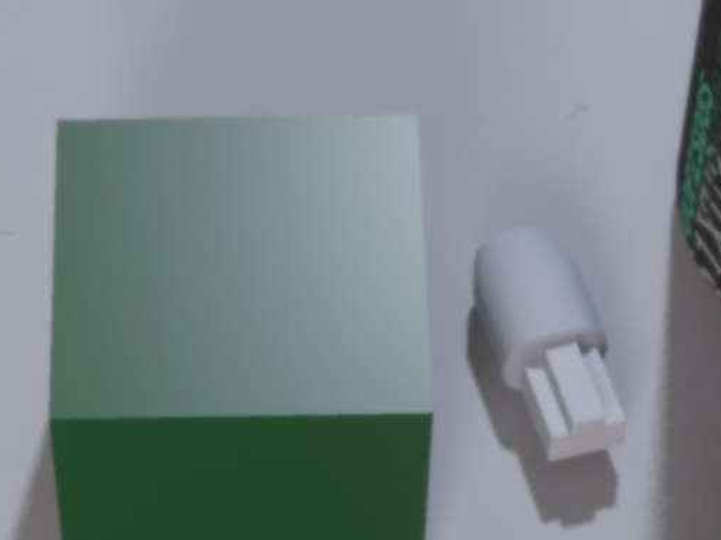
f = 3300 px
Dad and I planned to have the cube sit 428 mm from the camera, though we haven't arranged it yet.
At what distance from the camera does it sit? 449 mm
